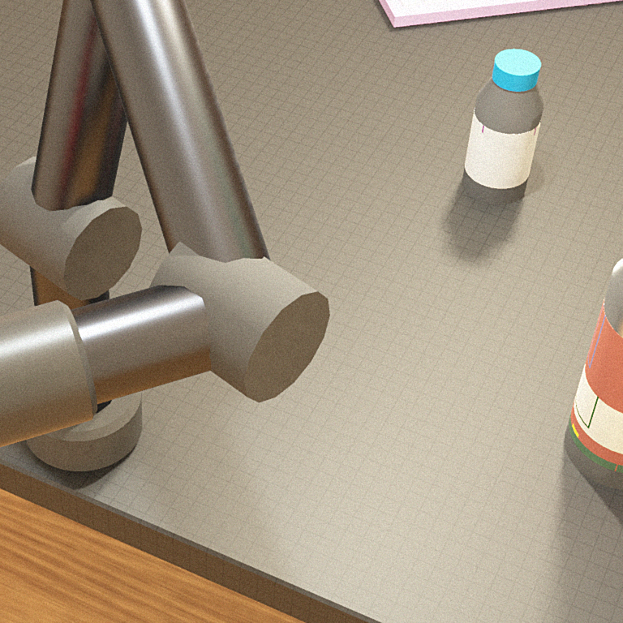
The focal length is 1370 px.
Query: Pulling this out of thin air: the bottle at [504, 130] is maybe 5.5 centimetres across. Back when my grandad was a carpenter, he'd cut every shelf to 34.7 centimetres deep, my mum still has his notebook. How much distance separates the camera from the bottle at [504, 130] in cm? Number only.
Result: 92.3
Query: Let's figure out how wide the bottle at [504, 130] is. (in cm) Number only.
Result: 4.4
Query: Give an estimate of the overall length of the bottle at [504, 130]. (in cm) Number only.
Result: 11.1
